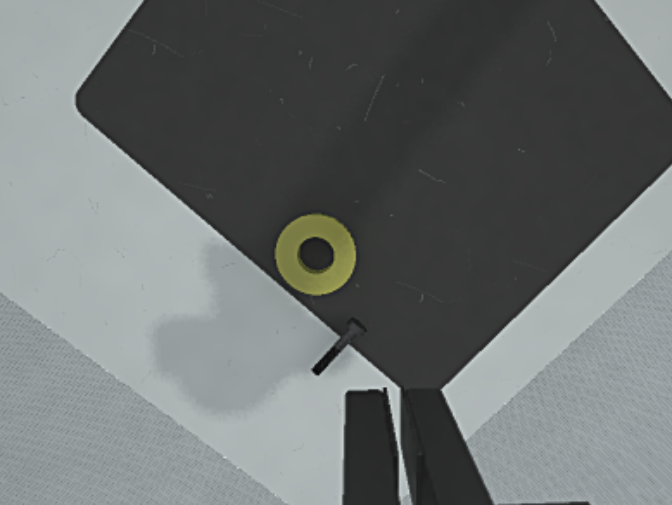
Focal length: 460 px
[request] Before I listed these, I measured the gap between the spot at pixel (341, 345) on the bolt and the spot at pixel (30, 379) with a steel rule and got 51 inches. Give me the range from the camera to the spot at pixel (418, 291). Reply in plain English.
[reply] Relative to the camera, the spot at pixel (418, 291) sits at a depth of 20.5 inches.
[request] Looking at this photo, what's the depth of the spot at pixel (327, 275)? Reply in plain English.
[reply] Measured from the camera, the spot at pixel (327, 275) is 19.6 inches away.
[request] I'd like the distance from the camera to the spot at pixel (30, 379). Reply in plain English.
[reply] The depth of the spot at pixel (30, 379) is 54.8 inches.
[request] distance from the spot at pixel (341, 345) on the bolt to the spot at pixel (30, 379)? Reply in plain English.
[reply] In the real scene, the spot at pixel (341, 345) on the bolt and the spot at pixel (30, 379) are separated by 51 inches, point to point.
